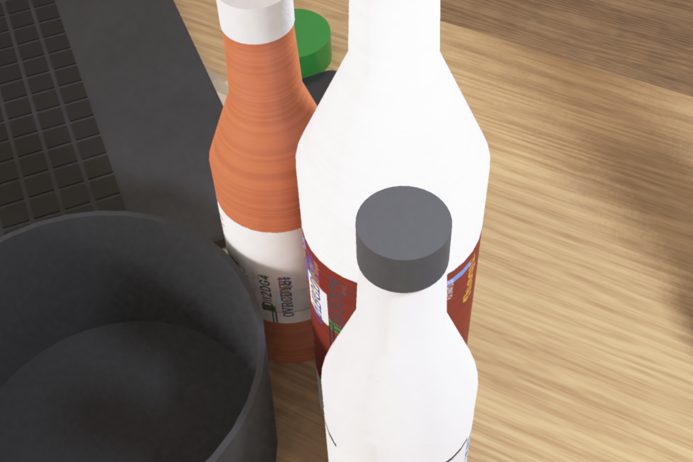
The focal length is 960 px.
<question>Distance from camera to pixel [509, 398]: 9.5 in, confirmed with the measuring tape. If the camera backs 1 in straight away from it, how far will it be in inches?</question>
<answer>10.5</answer>
